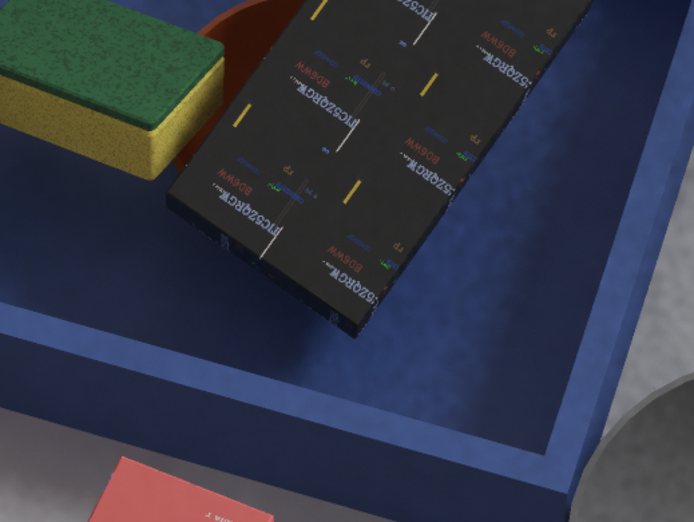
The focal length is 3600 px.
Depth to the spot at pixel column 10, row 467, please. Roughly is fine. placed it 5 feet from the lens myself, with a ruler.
5 feet
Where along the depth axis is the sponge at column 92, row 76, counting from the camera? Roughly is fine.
5 feet
